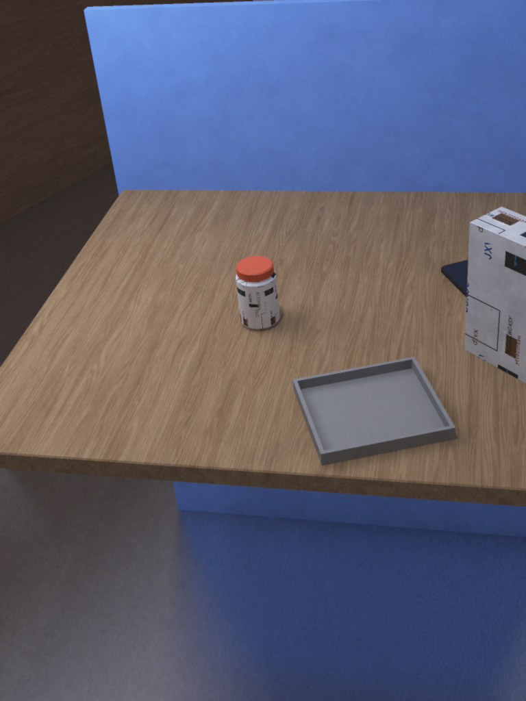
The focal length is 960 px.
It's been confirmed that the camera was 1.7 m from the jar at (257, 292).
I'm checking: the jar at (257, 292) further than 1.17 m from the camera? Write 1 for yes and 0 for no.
1
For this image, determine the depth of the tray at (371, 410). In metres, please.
~1.53 m
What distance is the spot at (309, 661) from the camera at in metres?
~2.43 m
